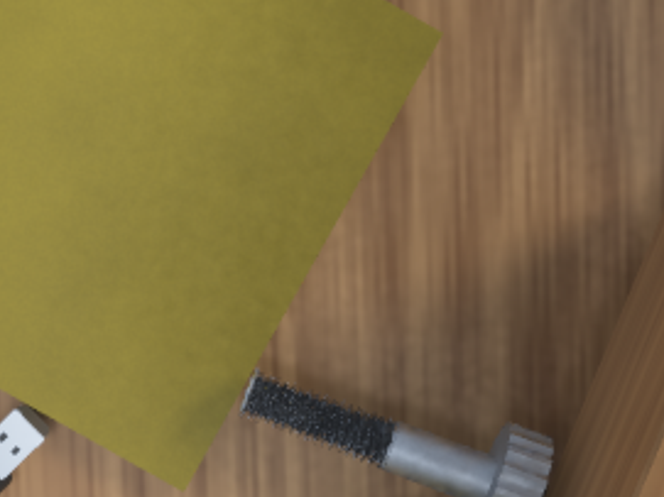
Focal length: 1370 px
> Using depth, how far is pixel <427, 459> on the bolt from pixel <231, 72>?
3.2 inches.
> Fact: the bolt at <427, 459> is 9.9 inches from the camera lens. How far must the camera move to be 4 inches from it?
5.9 inches.
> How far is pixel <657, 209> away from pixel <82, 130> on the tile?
4.4 inches.
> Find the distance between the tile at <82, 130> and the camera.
10.2 inches.
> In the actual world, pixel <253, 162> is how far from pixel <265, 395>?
1.7 inches.
